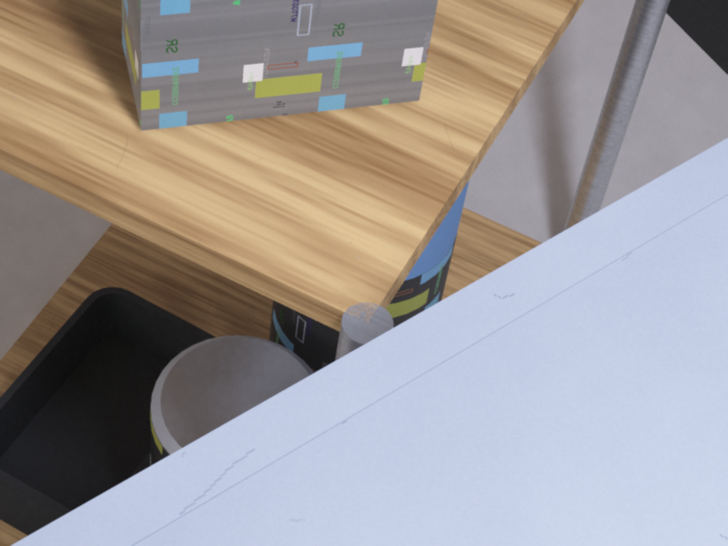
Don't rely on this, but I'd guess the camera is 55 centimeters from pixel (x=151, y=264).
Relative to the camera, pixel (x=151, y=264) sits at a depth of 88 centimeters.
